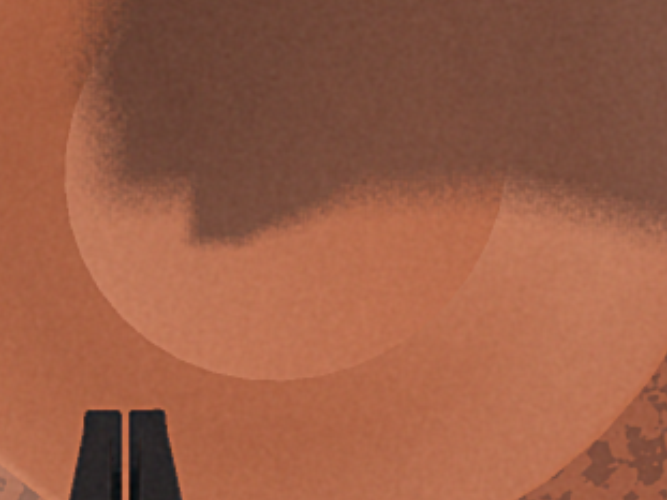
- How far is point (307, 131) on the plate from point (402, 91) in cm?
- 2.4cm
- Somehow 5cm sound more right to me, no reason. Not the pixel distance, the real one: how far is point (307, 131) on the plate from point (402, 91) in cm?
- 2.4cm
